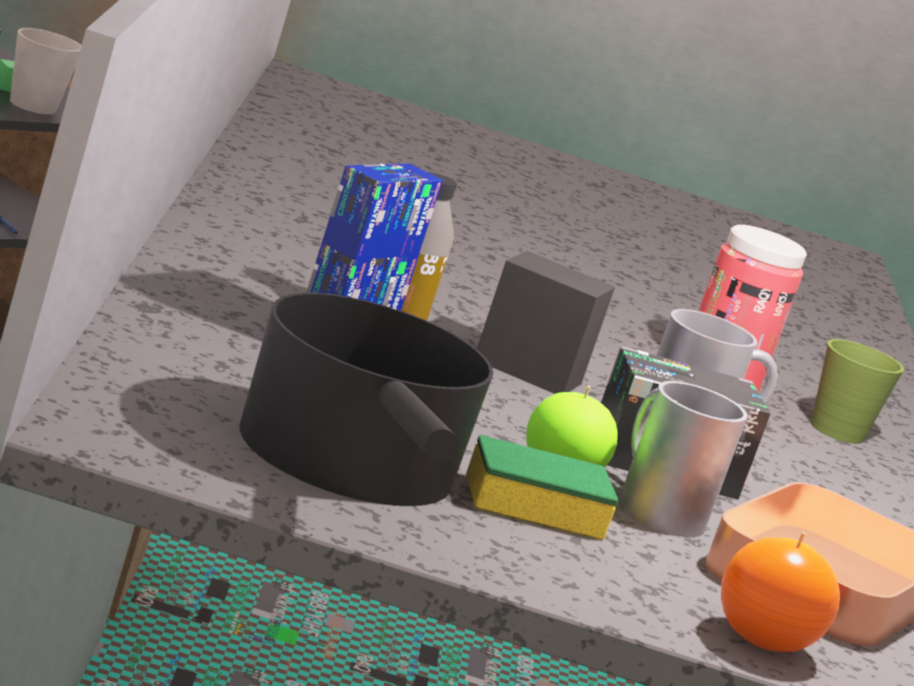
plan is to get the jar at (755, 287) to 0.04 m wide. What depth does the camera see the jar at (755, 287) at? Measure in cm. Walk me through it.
Actual span ≈ 7.7 cm
Endpoints: (712, 272), (792, 302)
Span in pixels = √((792 - 712)² + (302 - 272)²) = 85 px
Focal length ≈ 2550 px
Depth = focal length · actual span / span in pixels = 2550 · 7.7 / 85 = 231.0 cm
